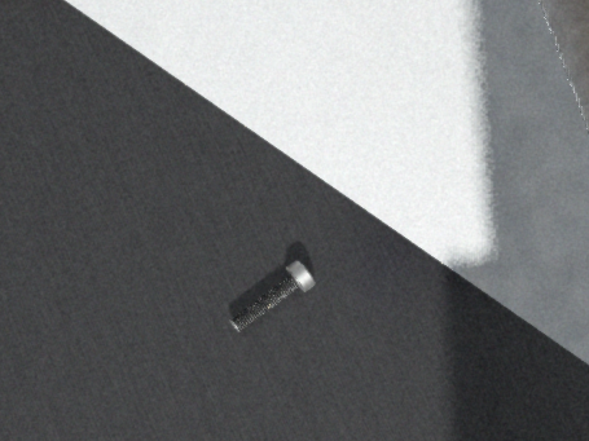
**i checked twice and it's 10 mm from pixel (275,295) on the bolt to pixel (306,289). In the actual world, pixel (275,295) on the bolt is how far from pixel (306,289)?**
It comes to 10 mm.

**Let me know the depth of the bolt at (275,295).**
457 mm from the camera.

